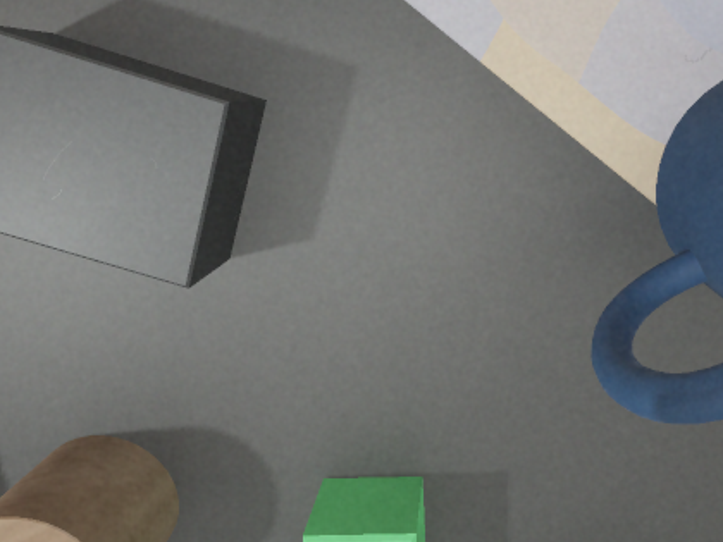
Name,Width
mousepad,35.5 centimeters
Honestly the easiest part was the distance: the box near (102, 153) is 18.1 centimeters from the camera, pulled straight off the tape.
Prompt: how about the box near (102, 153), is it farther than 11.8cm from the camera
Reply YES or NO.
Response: YES

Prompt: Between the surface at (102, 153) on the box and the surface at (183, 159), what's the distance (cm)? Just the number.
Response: 2

